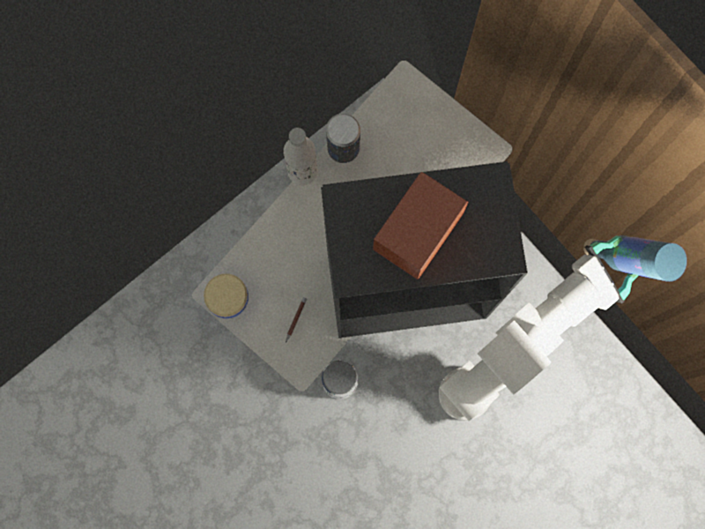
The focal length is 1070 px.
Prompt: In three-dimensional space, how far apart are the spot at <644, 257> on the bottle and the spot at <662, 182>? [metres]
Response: Going straight from the spot at <644, 257> on the bottle to the spot at <662, 182> covers 0.5 metres.

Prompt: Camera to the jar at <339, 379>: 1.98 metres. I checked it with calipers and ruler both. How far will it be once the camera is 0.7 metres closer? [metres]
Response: That comes to 1.28 metres.

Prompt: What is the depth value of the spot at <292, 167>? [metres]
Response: The range from the camera to the spot at <292, 167> is 2.05 metres.

